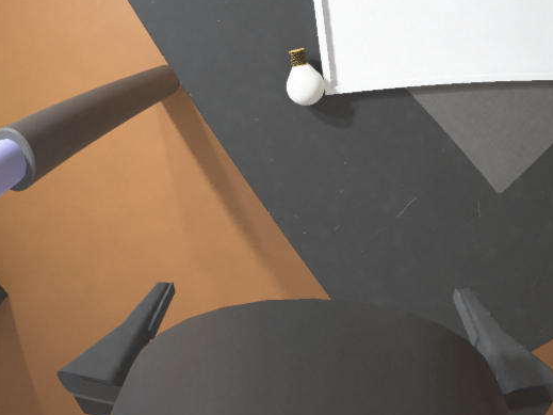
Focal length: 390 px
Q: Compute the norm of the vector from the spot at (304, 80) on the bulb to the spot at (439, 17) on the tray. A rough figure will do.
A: about 16 centimeters
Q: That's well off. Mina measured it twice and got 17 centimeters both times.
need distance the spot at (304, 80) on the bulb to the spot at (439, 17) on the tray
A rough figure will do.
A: 17 centimeters
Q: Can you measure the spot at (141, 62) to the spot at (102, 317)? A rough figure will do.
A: about 105 centimeters
